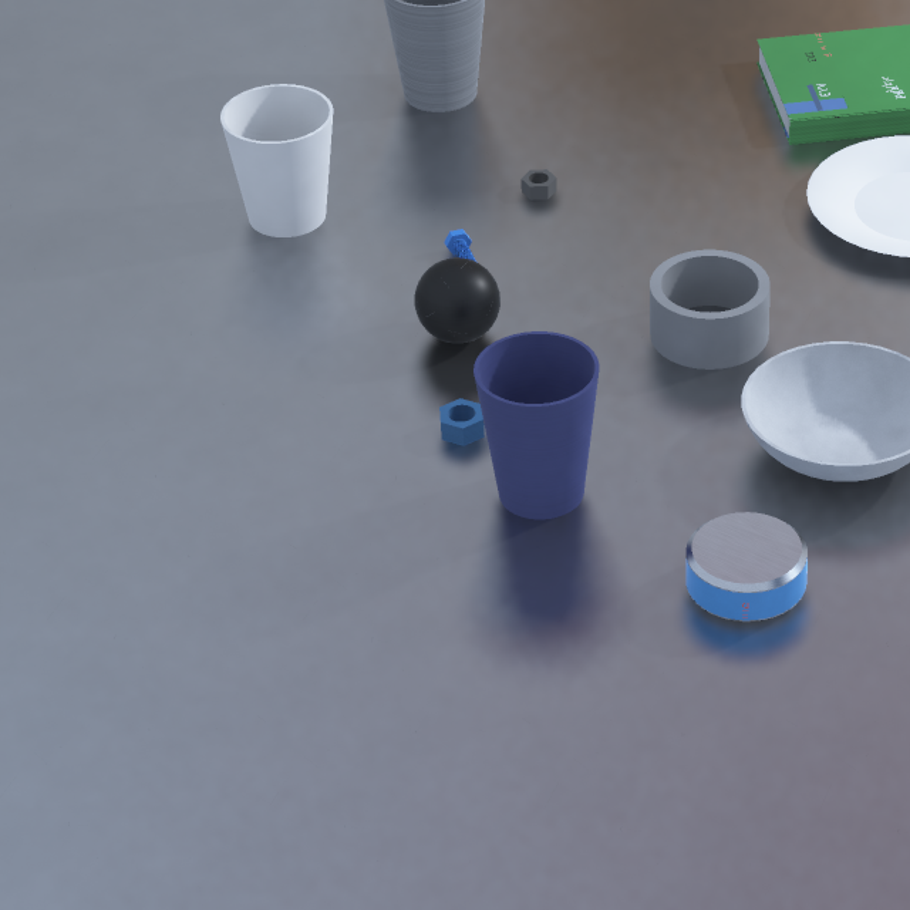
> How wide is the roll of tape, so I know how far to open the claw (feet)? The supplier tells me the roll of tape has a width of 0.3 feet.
0.3 feet.
